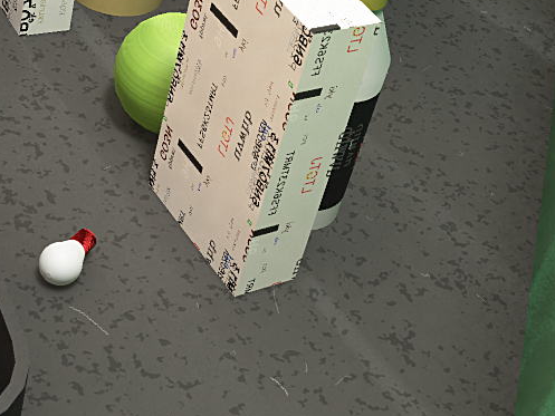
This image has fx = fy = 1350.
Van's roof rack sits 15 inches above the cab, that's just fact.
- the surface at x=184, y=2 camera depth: 36 inches
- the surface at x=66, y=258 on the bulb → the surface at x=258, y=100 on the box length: 5 inches
